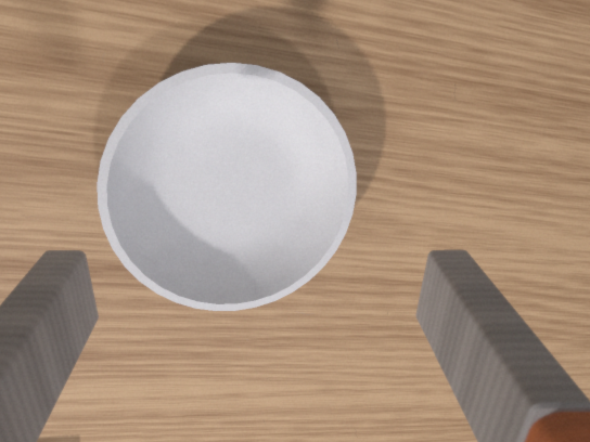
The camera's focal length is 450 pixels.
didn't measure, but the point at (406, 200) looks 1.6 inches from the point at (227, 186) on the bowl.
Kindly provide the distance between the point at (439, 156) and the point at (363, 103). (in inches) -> Around 1.6 inches.
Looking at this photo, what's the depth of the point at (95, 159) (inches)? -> Around 6.1 inches.
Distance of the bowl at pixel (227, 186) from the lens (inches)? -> Around 6.6 inches.
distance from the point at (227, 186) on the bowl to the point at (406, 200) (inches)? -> Around 3.1 inches.
